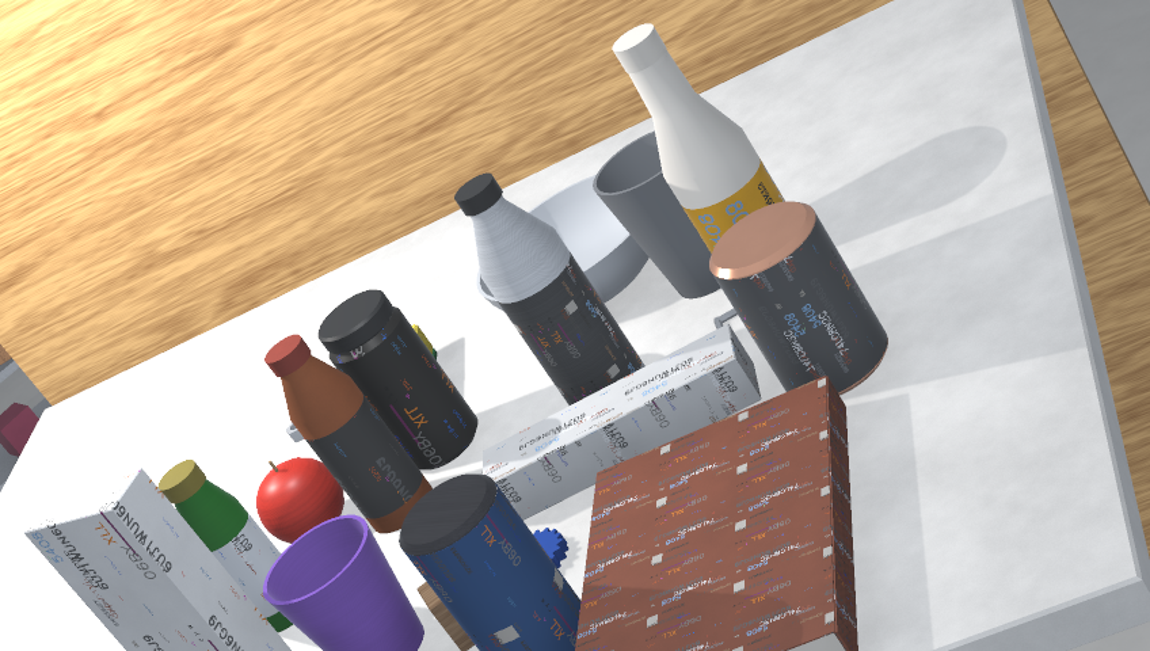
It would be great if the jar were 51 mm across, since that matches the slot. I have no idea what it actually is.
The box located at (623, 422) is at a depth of 1357 mm.
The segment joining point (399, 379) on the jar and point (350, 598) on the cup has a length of 226 mm.
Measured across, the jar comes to 55 mm.
